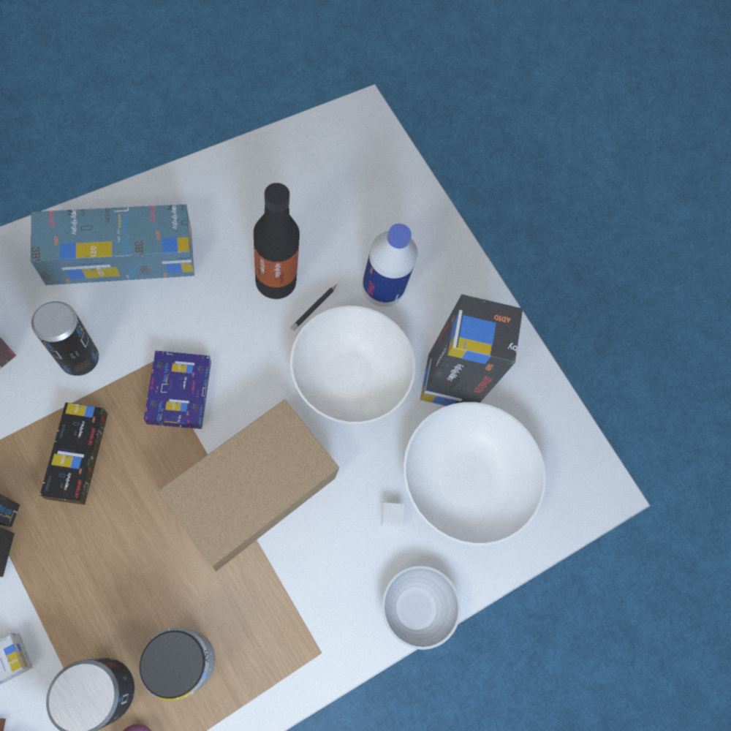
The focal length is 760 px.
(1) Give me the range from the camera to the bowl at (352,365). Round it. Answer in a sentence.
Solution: It's roughly 108 centimetres from the lens.
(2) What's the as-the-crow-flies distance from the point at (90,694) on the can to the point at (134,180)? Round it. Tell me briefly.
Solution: Roughly 71 centimetres.
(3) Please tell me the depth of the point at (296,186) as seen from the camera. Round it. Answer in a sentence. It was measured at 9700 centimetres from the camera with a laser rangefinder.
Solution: About 117 centimetres, going by the photo. Is 9700 centimetres a typo?
